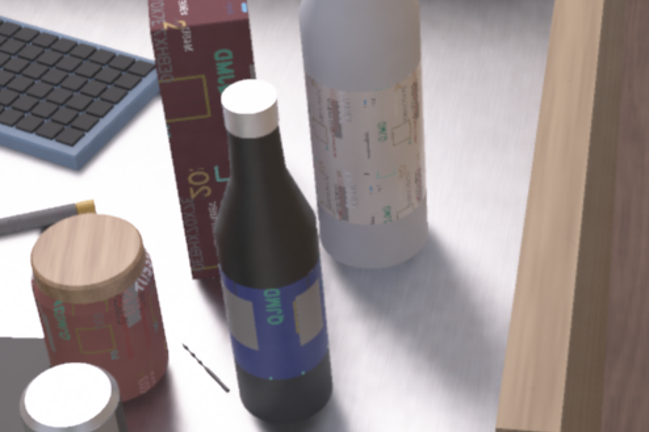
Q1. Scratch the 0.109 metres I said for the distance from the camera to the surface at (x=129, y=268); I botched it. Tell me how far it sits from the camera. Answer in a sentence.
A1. Relative to the camera, the surface at (x=129, y=268) sits at a depth of 0.99 metres.

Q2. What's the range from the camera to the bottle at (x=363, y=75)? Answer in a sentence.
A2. The scene depth at the bottle at (x=363, y=75) is 1.021 metres.

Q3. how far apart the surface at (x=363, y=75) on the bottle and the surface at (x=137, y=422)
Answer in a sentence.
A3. From the surface at (x=363, y=75) on the bottle to the surface at (x=137, y=422) it is 0.259 metres.

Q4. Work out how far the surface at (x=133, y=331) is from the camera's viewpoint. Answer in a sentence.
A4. In camera coordinates, the surface at (x=133, y=331) has a depth of 1.012 metres.

